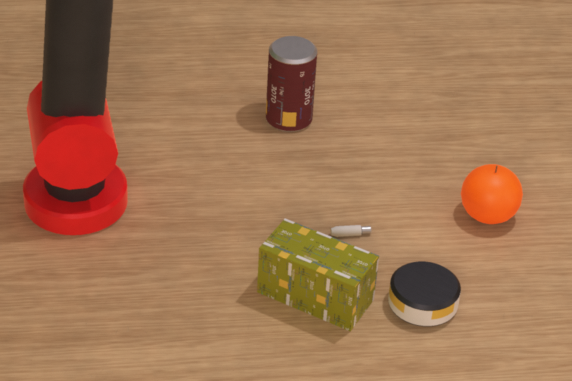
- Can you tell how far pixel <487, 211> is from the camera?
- 5.8 feet
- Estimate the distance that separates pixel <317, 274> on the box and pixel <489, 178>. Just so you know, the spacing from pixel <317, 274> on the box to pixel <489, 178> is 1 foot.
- 1 foot
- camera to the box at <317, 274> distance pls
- 5.6 feet
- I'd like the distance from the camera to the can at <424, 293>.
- 5.7 feet
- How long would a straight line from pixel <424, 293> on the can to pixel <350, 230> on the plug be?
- 0.6 feet
